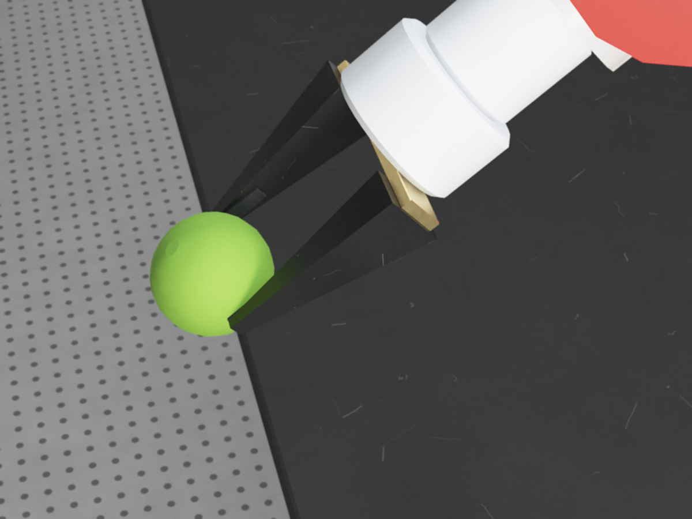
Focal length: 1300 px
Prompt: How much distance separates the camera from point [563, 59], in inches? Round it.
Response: 22

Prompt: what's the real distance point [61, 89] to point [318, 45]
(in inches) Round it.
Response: 45

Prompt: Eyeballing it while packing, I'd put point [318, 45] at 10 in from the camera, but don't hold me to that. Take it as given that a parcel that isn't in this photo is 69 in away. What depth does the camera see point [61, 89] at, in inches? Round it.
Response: 87

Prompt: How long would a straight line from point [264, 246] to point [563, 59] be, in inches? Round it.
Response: 7

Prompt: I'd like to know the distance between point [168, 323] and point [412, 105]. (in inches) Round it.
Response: 49

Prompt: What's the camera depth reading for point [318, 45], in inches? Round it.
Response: 46

